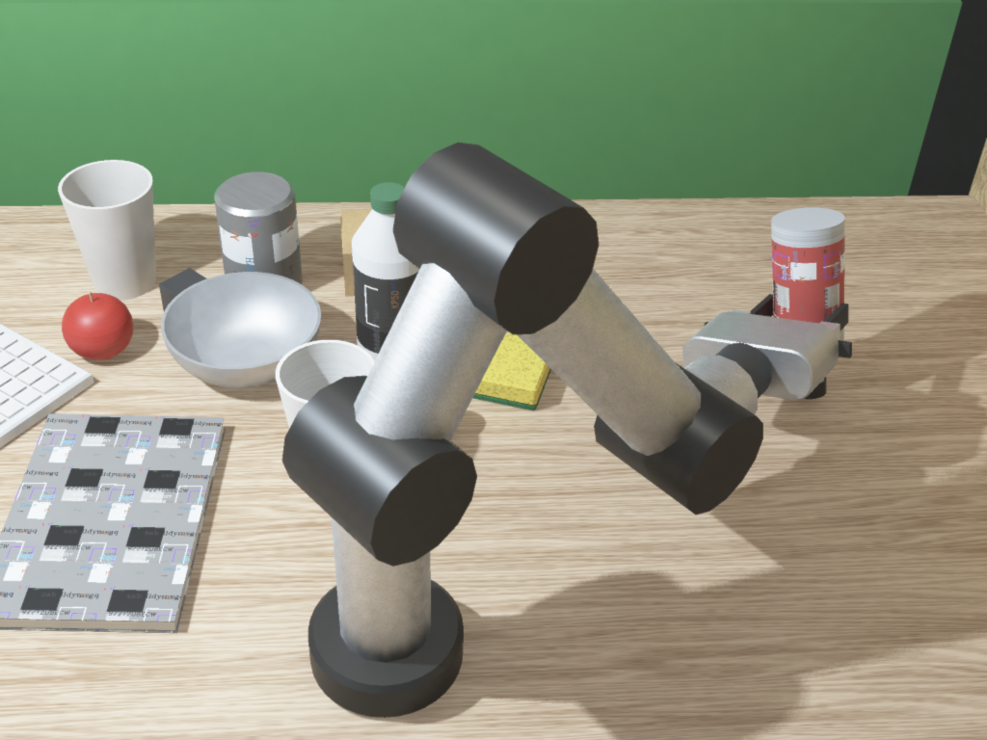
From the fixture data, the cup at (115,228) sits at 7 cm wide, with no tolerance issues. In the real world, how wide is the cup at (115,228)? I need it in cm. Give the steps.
True size ≈ 7.0 cm, as given
No estimate is needed, so the answer is 7.0 cm.
